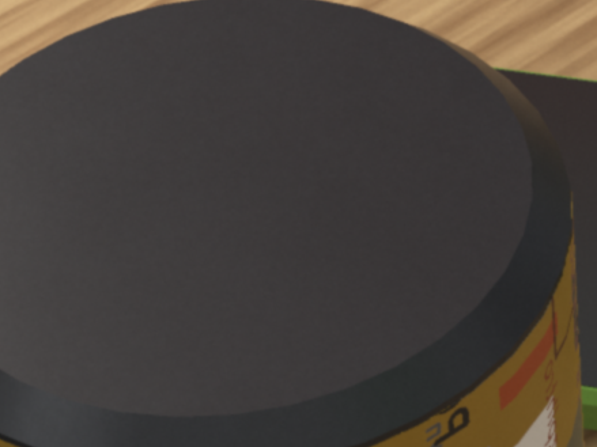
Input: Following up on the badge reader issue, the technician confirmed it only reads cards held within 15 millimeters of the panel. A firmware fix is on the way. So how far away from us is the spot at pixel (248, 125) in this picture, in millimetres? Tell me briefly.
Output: Around 372 millimeters.
